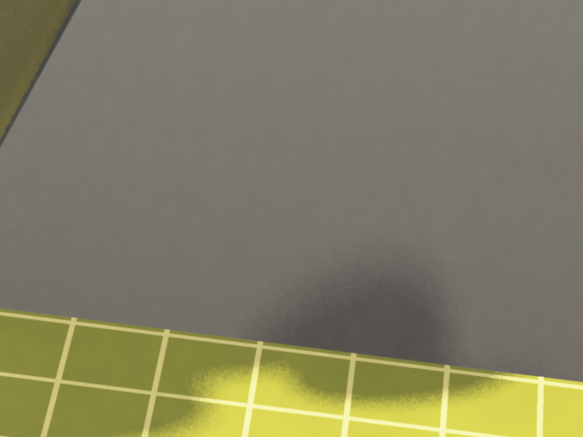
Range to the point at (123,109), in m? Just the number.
1.45
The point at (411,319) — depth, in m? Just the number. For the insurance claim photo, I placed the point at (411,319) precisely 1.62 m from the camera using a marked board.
1.62
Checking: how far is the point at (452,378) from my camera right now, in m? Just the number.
1.38
